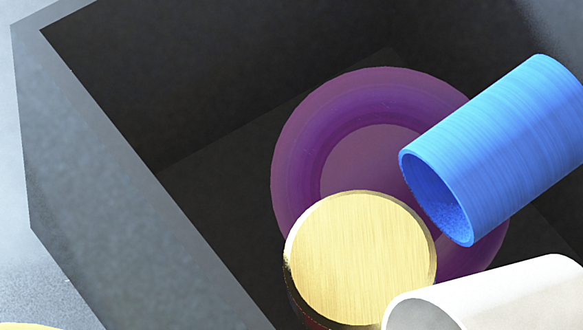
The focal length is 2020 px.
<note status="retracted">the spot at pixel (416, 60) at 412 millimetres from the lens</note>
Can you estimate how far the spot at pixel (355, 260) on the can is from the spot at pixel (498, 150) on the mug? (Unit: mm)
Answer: approx. 111 millimetres
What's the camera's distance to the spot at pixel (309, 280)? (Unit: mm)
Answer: approx. 1113 millimetres
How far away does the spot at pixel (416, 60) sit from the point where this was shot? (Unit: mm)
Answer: approx. 1406 millimetres
